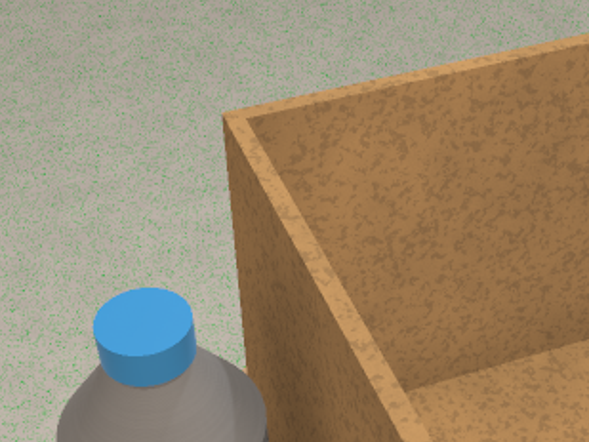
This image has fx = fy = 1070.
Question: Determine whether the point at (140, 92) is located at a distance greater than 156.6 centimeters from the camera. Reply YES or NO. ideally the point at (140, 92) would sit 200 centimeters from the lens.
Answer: YES

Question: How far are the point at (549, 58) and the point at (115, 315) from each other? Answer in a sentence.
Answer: The 3D distance between the point at (549, 58) and the point at (115, 315) comes to 19.4 centimeters.

